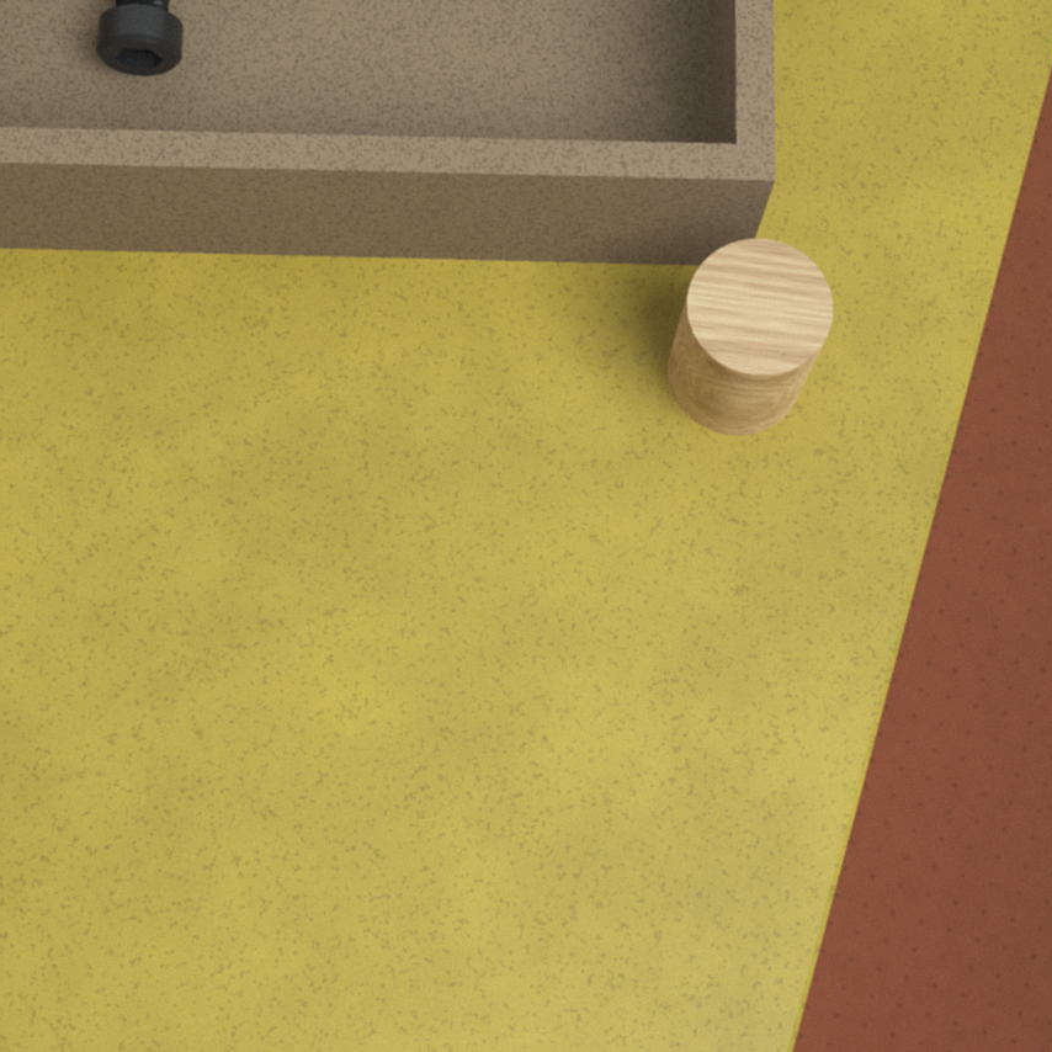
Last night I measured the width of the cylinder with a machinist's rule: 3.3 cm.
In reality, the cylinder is 3.3 cm wide.
